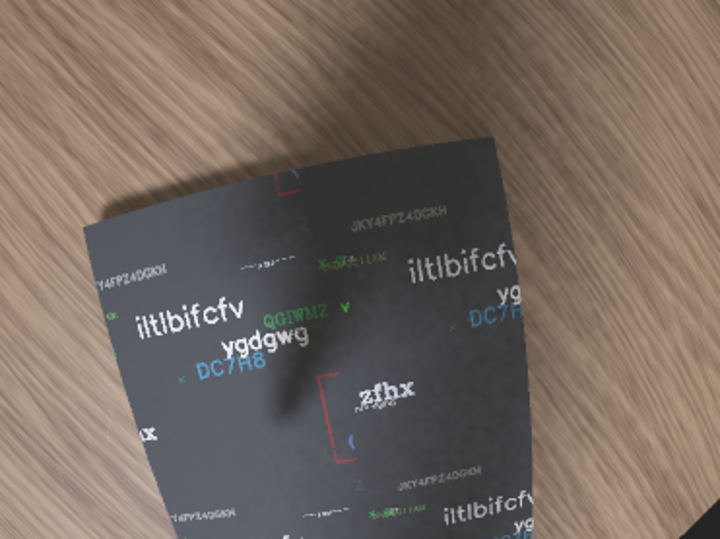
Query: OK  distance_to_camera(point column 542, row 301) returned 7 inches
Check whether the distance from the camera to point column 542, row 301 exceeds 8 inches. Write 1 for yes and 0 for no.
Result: 0
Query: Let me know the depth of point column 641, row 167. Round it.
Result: 7 inches
